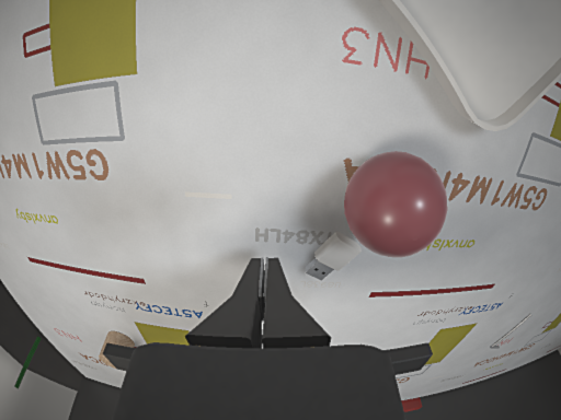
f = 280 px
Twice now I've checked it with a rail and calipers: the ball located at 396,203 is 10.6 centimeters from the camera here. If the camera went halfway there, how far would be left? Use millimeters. 53 mm
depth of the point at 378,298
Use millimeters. approx. 214 mm
